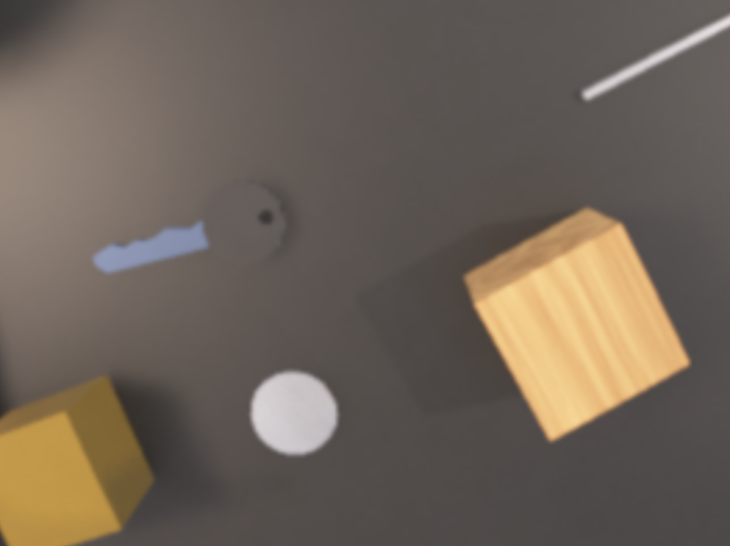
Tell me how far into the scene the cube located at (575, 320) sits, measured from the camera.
0.202m
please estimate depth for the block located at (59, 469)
0.218m
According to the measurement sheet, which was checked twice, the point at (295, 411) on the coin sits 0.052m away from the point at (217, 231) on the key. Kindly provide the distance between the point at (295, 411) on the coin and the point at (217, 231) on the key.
0.052m
